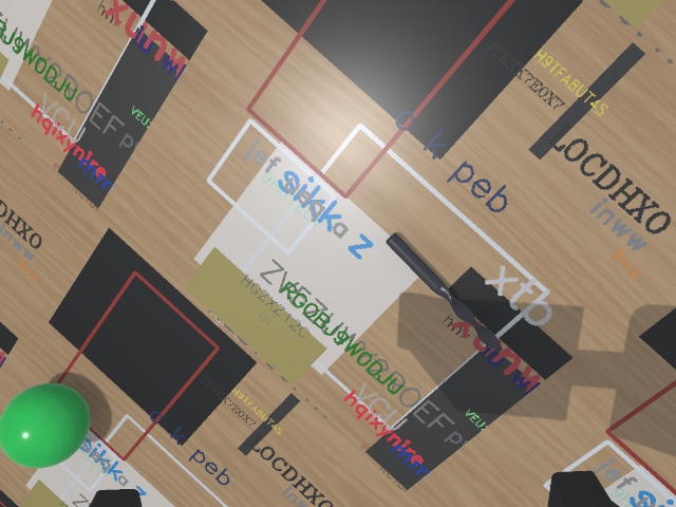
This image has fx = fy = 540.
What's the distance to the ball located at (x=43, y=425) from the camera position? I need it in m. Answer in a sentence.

Along the camera's viewing axis, the ball located at (x=43, y=425) is 0.25m out.

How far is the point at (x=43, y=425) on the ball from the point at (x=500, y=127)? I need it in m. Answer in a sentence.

The direct distance between the point at (x=43, y=425) on the ball and the point at (x=500, y=127) works out to 0.236m.

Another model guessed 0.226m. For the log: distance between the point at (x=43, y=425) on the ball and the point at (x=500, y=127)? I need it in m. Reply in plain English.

Straight-line distance, the point at (x=43, y=425) on the ball to the point at (x=500, y=127): 0.236m.

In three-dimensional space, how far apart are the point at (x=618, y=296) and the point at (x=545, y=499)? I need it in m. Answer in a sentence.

As the crow flies, the point at (x=618, y=296) to the point at (x=545, y=499) is 0.093m.

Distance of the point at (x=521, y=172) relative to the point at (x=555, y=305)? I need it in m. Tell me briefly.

Straight-line distance, the point at (x=555, y=305) to the point at (x=521, y=172): 0.052m.

